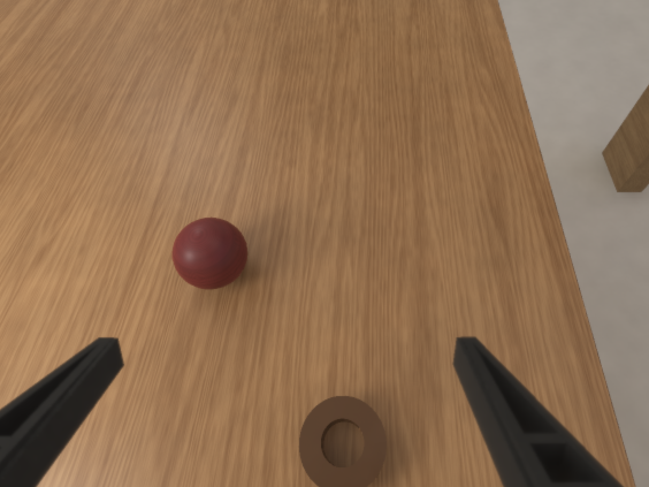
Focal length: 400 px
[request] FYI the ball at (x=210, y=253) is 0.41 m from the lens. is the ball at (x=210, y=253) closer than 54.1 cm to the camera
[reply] yes
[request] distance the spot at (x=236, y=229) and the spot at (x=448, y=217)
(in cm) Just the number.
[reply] 25.1
